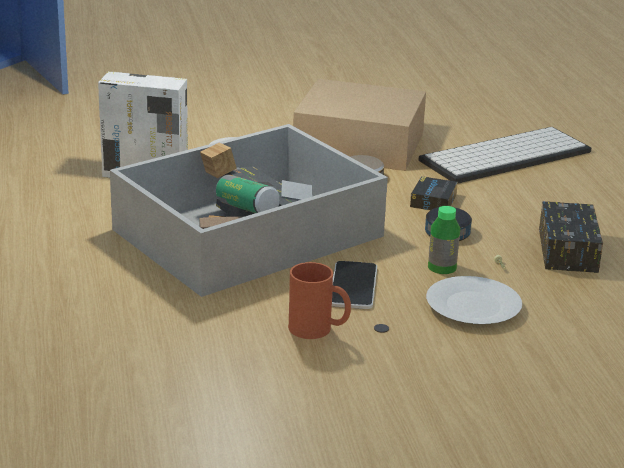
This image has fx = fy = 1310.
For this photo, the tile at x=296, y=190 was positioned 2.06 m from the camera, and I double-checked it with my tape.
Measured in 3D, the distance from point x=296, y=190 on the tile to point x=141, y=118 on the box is 0.32 m.
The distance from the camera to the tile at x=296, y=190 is 2.06 m.
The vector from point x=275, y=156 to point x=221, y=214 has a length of 0.16 m.
